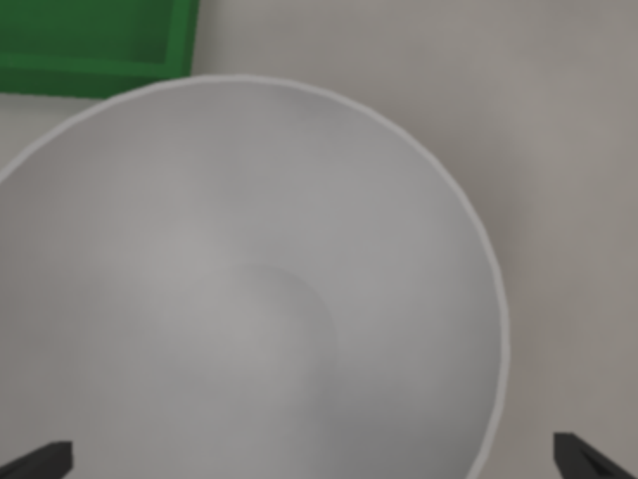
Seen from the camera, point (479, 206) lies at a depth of 311 millimeters.
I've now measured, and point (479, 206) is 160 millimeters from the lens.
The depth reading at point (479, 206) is 160 millimeters.
